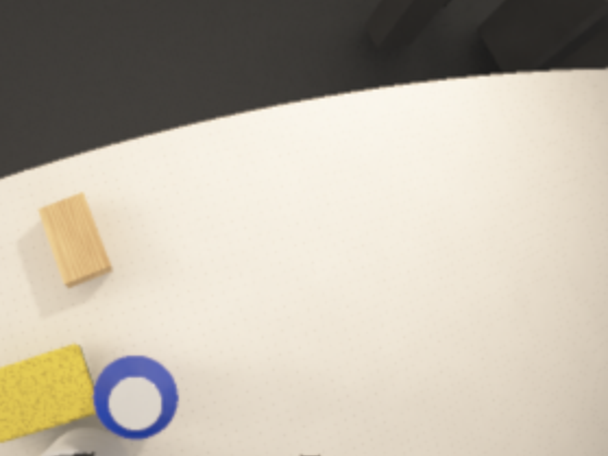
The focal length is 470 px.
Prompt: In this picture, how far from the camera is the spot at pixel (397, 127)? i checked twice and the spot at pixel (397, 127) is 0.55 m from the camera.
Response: It's 0.55 m away.

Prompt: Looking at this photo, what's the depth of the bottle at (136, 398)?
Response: The camera is 0.234 m from the bottle at (136, 398).

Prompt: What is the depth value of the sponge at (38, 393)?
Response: The camera is 0.314 m from the sponge at (38, 393).

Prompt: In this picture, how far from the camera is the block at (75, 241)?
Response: That's 0.364 m.

